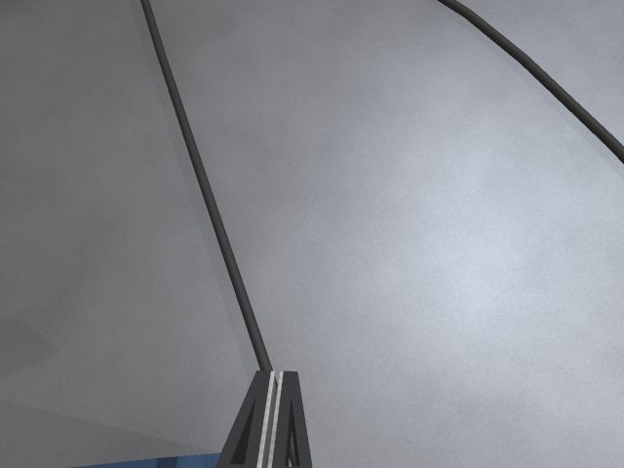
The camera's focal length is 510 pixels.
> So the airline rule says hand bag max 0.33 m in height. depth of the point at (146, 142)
It's about 0.187 m away.
